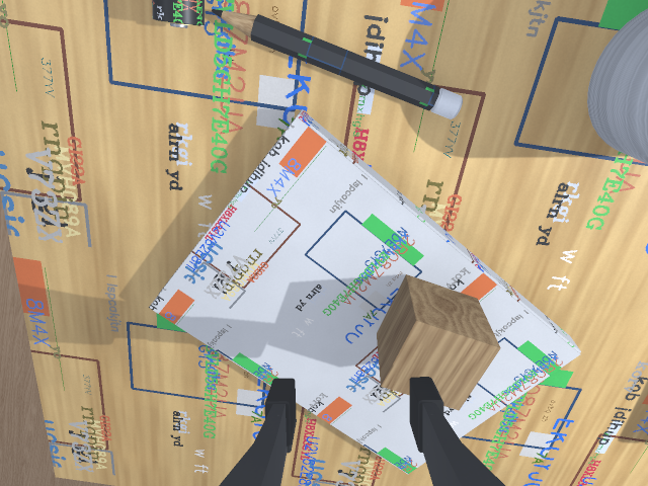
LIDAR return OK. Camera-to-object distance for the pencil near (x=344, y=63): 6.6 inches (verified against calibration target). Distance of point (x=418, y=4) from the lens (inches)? 6.5 inches
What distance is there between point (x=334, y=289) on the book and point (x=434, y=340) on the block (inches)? 2.1 inches
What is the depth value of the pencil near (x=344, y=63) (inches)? 6.6 inches
